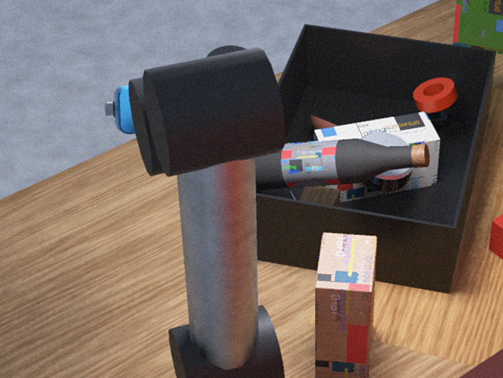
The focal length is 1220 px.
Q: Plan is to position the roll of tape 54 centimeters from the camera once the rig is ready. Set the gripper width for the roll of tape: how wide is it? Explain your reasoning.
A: Distance ≈ 176.8 cm
Edge pixels: (415, 101), (455, 88)
Size in the image = sqrt((455 - 415)^2 + (101 - 88)^2) = 42 px
Real size = distance * size in the image / focal length = 176.8 * 42 / 1220 = 6.1 cm
